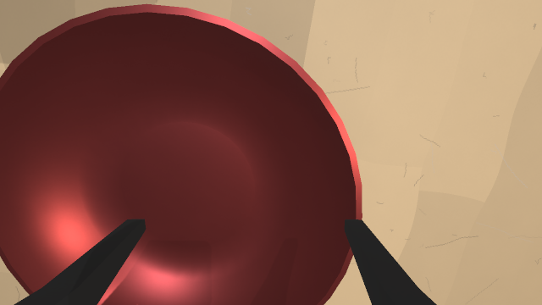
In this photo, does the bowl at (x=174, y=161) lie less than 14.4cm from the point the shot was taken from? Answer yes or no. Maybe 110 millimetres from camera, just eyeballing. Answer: No
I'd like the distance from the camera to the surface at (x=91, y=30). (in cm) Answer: About 13.1cm
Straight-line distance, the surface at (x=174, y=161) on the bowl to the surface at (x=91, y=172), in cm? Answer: About 4.9cm
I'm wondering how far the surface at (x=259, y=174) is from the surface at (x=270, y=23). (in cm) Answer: About 8.3cm
